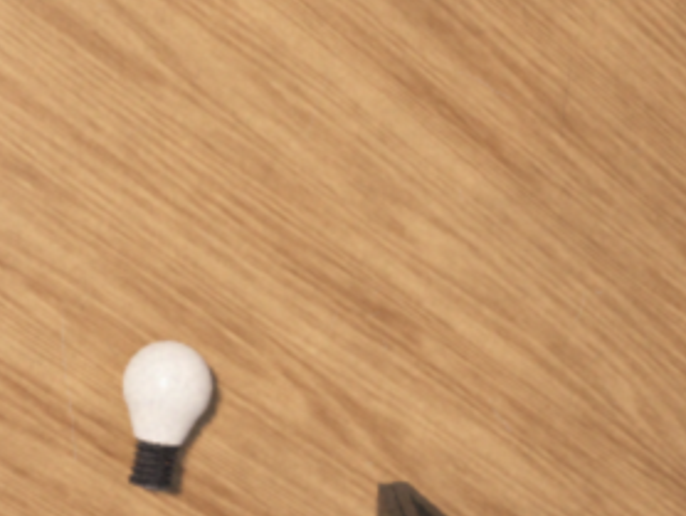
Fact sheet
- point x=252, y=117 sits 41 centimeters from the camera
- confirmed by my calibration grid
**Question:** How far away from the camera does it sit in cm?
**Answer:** 41 centimeters

